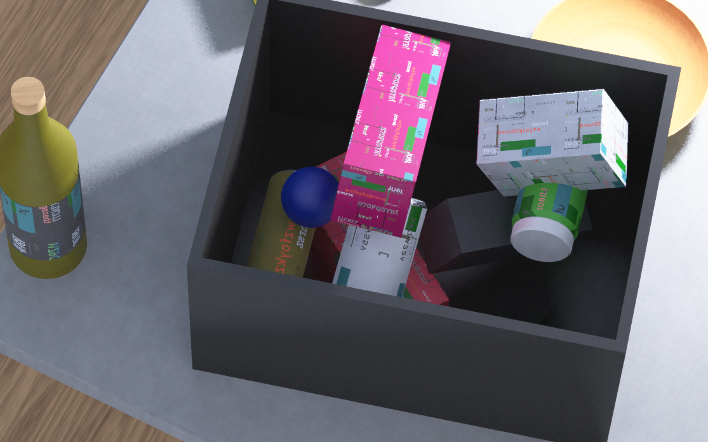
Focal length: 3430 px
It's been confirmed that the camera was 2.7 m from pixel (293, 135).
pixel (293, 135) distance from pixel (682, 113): 0.31 m
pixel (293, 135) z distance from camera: 2.7 m
